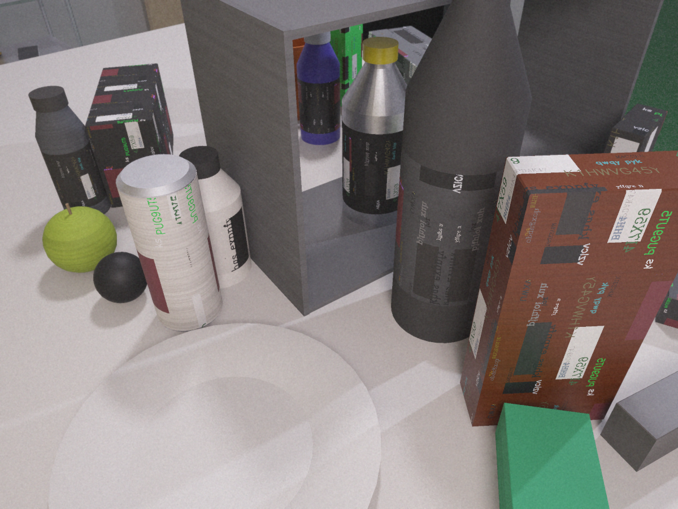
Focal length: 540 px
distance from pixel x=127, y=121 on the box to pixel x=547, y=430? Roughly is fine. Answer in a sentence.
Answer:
It comes to 0.45 meters.
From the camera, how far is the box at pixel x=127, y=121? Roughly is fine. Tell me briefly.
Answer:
0.52 meters from the camera.
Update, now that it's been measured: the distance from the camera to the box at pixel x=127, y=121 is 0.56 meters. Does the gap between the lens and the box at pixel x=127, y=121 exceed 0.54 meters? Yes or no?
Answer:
yes
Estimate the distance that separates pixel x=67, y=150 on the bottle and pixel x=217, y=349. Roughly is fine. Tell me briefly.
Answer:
0.27 meters
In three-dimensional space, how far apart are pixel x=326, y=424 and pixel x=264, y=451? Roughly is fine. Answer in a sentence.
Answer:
I get 0.05 meters.
